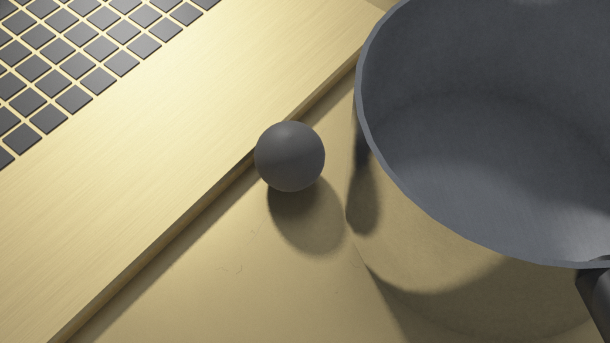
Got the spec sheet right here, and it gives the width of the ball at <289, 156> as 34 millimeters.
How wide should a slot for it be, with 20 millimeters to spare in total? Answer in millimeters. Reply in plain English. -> That comes to 54 millimeters.
